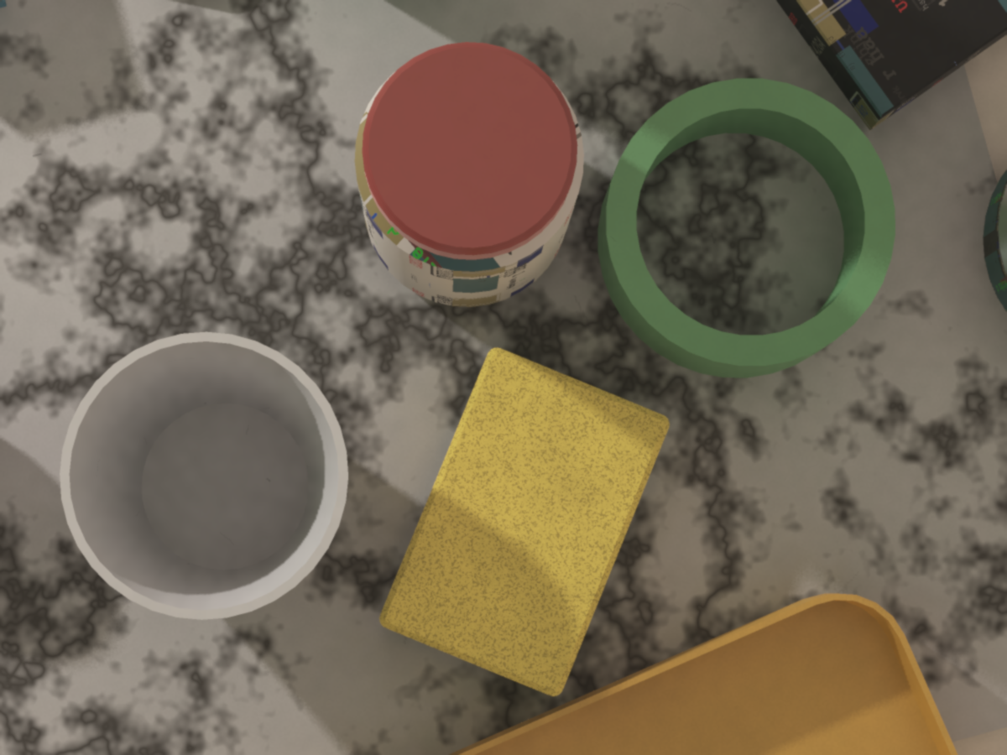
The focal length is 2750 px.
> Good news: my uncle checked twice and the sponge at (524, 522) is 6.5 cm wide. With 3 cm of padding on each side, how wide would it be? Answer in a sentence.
That comes to 12.5 cm.
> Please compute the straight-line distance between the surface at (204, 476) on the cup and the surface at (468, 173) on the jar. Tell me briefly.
17.4 cm
